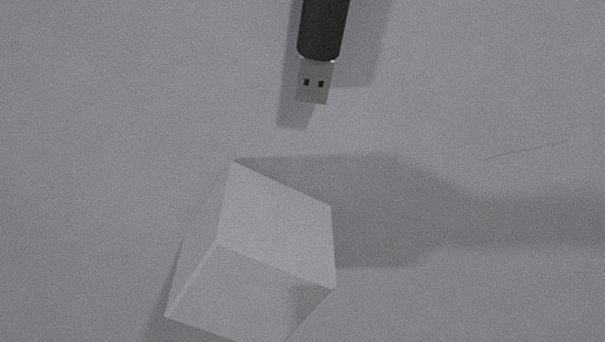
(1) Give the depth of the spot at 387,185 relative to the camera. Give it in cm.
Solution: Approximately 15.6 centimeters
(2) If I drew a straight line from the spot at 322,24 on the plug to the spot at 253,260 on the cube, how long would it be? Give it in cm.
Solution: Approximately 5.8 centimeters
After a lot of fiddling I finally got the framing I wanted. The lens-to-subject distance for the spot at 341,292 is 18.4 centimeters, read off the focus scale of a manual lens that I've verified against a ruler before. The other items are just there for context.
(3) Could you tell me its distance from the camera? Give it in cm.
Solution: 18.4 centimeters
